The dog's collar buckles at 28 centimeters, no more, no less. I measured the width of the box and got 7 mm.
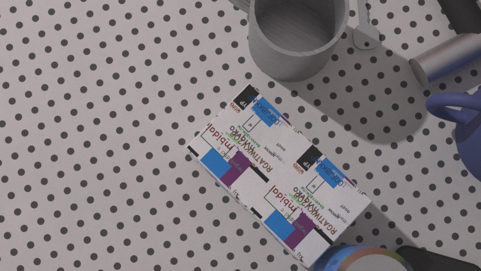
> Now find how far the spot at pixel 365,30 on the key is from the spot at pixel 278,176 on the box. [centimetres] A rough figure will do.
approx. 16 centimeters
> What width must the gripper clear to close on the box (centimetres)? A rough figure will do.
That 7 mm doesn't fit this picture. I'd estimate 7 centimeters.
